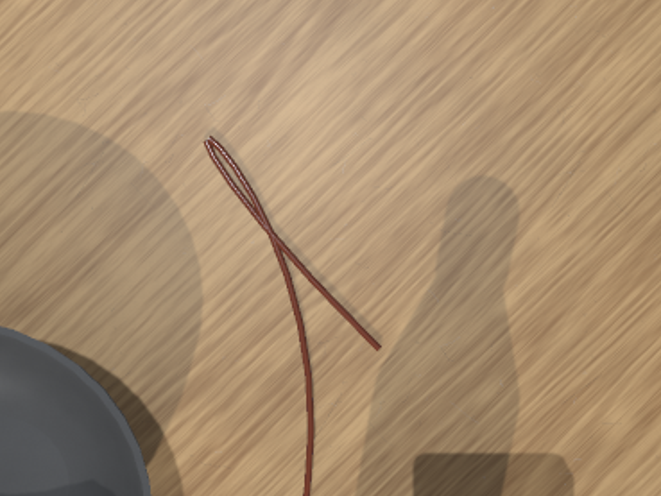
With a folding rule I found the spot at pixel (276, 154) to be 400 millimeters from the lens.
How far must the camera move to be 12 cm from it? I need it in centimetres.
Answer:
28 cm
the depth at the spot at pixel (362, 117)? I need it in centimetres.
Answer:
39.8 cm
